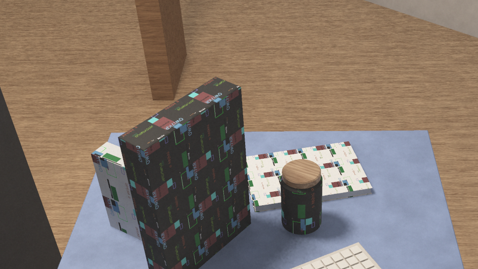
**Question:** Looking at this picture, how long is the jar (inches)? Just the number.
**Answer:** 5.4

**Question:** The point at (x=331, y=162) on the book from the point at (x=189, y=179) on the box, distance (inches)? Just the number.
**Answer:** 15.9

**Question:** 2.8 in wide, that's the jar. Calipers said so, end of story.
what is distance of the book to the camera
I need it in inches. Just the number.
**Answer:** 50.2

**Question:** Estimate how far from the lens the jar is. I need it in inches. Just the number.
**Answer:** 42.3

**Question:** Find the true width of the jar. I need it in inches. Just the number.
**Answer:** 2.8

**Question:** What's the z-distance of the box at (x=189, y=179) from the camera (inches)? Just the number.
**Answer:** 38.1

